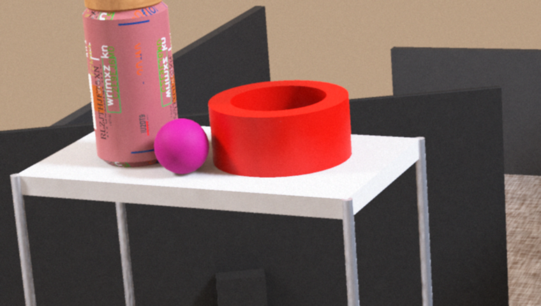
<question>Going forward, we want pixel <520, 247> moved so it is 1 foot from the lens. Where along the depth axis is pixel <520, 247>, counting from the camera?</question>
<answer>9.2 feet, roughly.</answer>
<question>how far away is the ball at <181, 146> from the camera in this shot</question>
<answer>Its depth is about 4.3 feet.</answer>
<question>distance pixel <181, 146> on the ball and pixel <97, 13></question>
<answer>That's roughly 0.4 feet.</answer>
